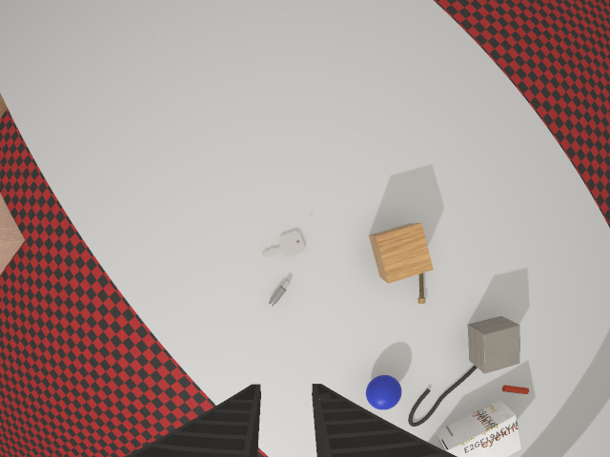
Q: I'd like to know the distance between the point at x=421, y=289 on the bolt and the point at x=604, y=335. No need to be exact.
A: 33 cm.
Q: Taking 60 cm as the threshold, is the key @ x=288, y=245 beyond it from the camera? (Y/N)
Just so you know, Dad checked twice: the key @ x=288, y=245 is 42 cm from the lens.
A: N.
